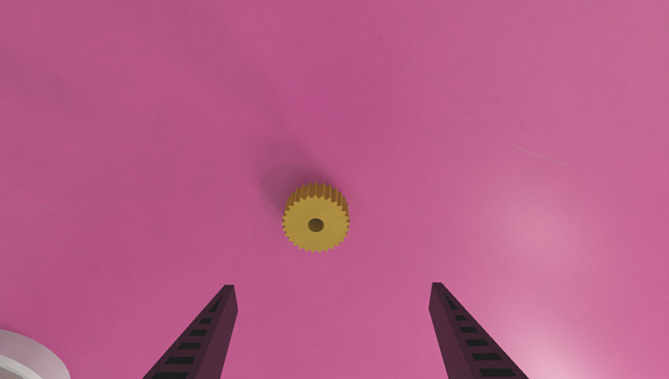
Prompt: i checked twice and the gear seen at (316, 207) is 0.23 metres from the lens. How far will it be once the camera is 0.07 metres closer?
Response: 0.16 metres

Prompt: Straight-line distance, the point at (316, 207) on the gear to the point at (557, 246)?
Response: 0.183 metres

